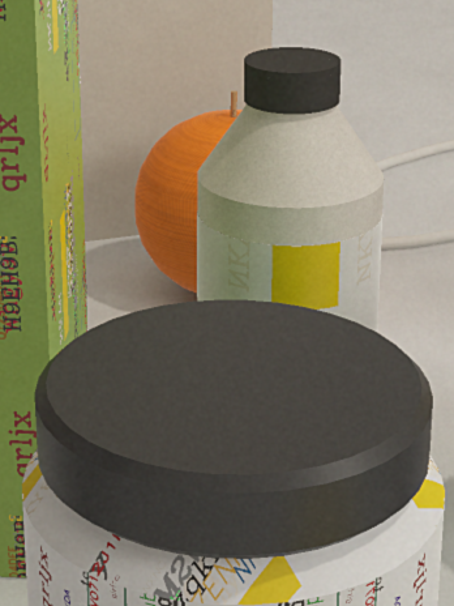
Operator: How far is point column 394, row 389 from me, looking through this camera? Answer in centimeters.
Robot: ~25.8 centimetres
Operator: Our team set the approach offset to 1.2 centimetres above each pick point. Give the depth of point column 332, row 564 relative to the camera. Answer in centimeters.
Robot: ~24.2 centimetres
